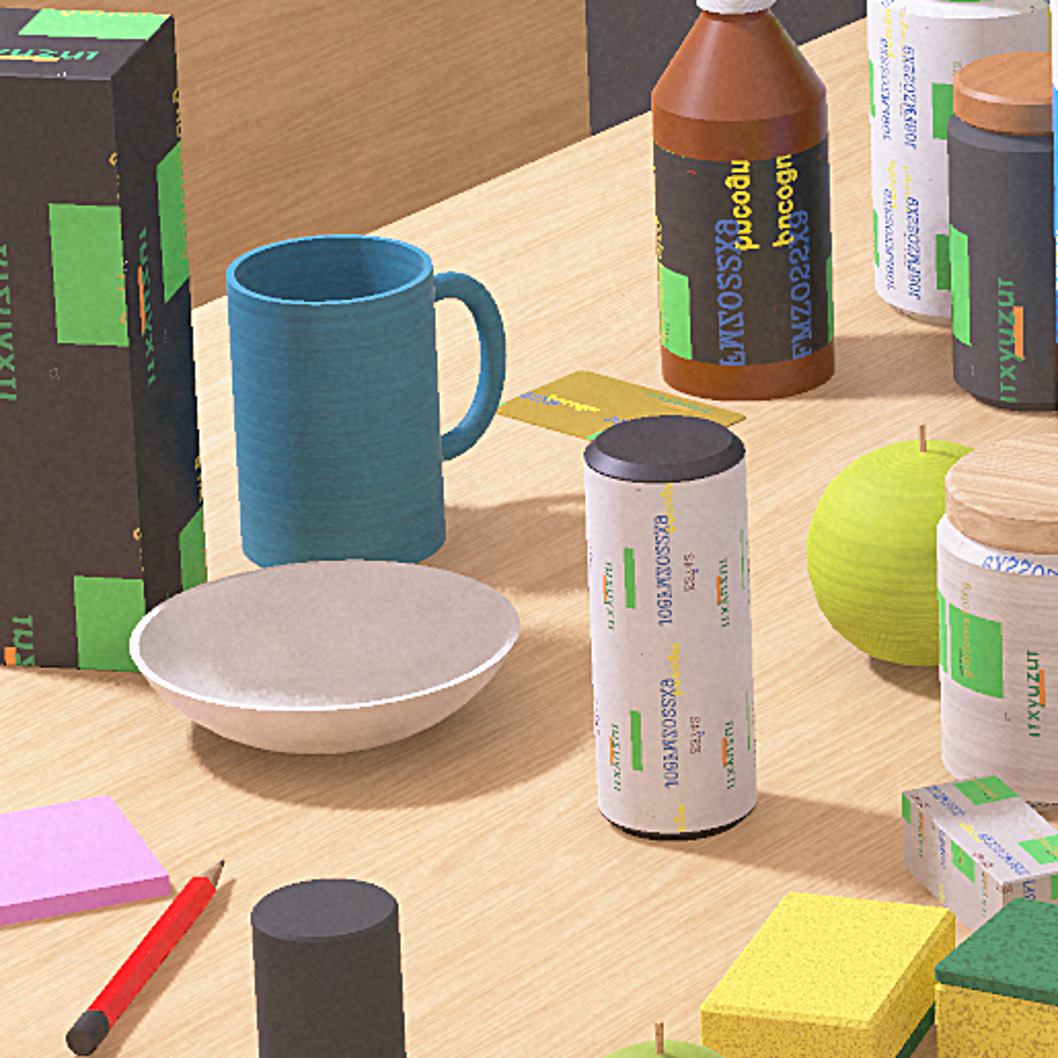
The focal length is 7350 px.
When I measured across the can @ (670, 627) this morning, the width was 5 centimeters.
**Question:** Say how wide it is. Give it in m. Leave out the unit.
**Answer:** 0.05

